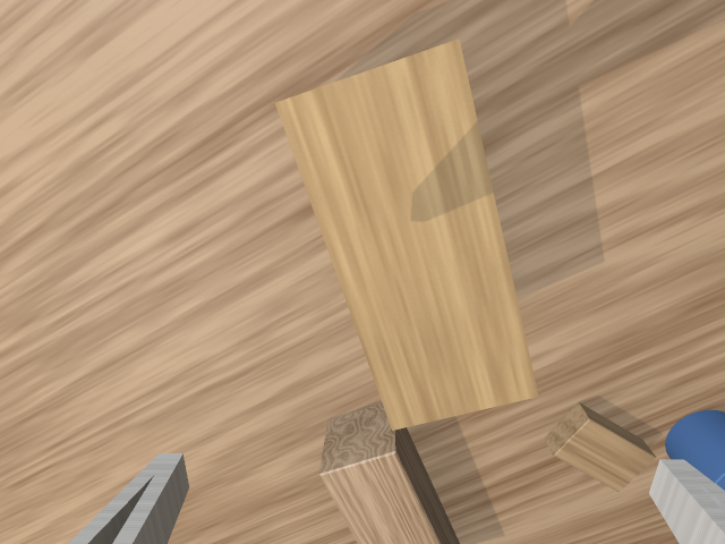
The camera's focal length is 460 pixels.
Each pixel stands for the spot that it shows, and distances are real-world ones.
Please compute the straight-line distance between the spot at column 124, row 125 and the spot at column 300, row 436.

Straight line: 189 mm.

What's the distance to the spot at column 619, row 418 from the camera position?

Maybe 258 mm.

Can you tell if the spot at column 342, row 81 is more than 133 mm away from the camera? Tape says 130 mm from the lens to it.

Nope.

